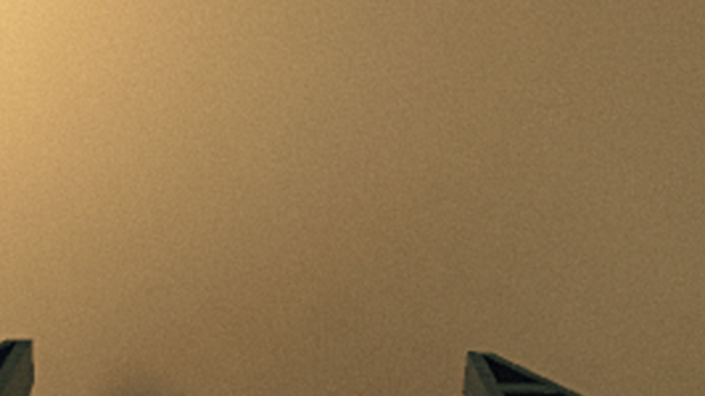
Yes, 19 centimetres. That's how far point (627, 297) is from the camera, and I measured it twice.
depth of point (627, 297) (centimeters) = 19
